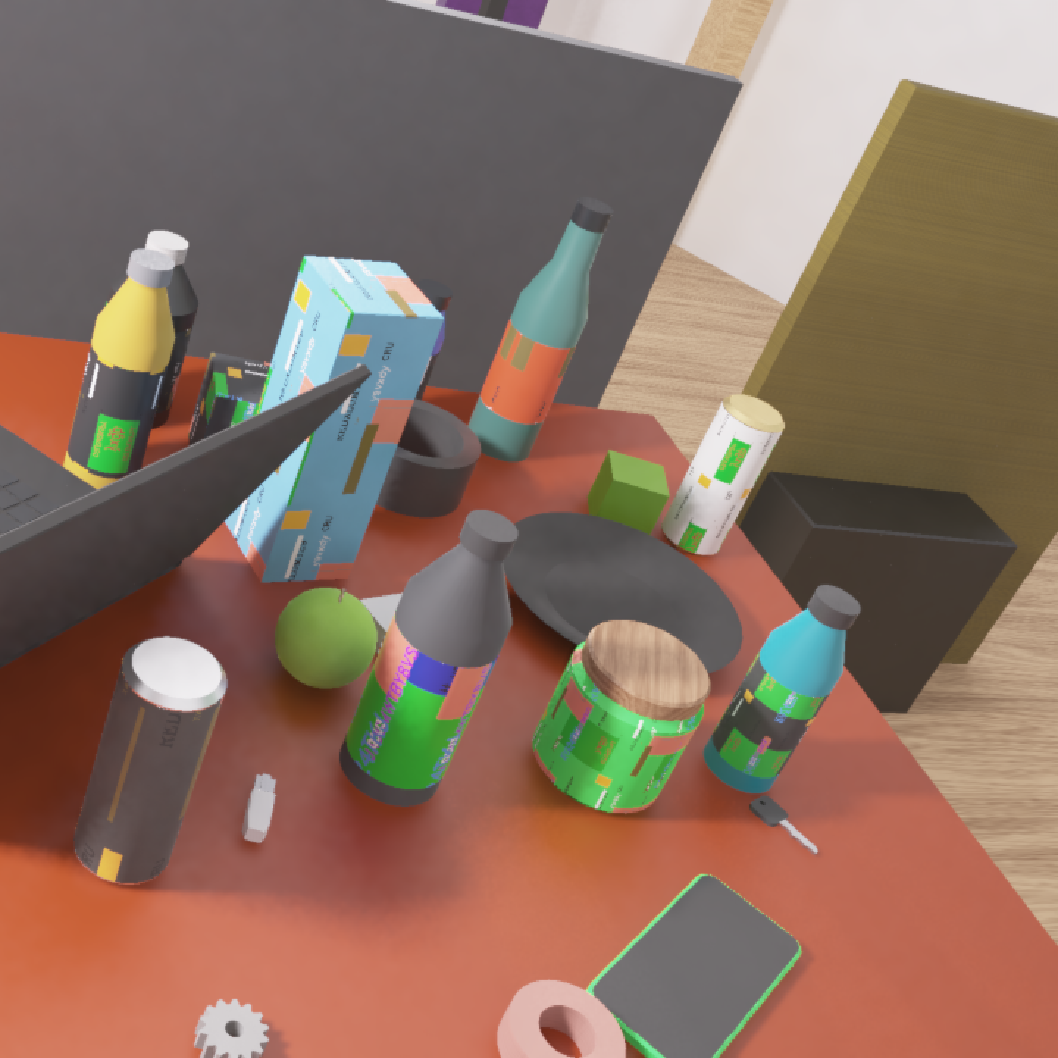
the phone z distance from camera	84.9 cm
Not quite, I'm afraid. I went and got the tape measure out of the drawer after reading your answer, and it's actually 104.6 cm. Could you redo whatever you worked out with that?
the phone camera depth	104.6 cm
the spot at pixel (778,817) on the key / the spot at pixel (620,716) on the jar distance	20.8 cm
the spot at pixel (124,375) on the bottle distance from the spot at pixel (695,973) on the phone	65.4 cm
